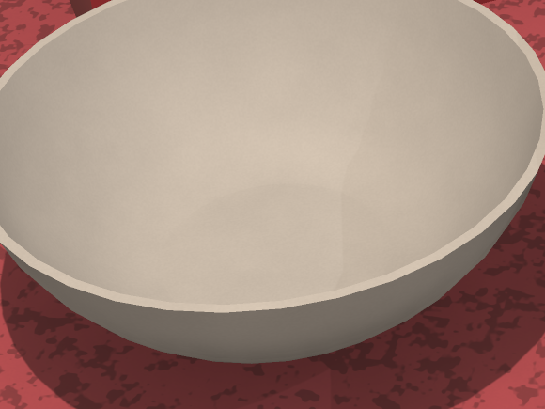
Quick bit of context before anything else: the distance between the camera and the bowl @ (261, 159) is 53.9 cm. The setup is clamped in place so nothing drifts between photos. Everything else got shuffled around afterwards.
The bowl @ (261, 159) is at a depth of 53.9 cm.
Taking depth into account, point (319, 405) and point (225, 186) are 8.9 cm apart.
